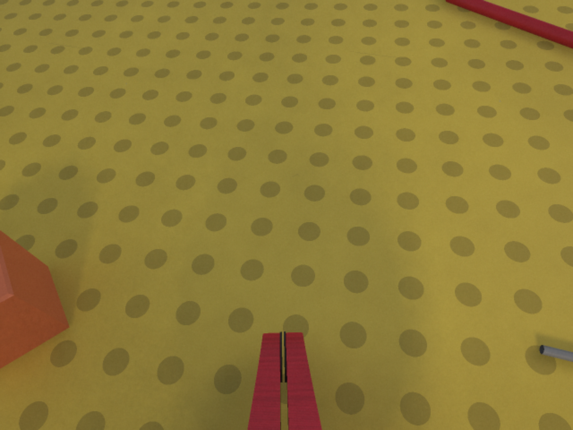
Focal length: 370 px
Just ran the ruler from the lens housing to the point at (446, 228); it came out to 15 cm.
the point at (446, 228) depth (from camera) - 15 cm
